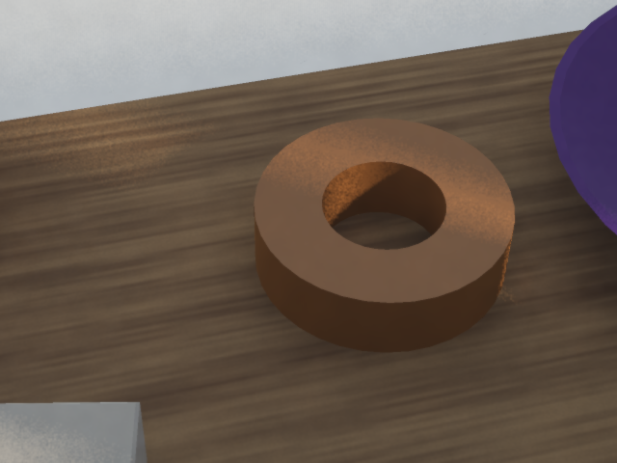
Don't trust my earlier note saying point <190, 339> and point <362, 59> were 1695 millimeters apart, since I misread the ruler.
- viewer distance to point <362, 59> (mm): 1566
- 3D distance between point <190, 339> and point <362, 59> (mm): 1259
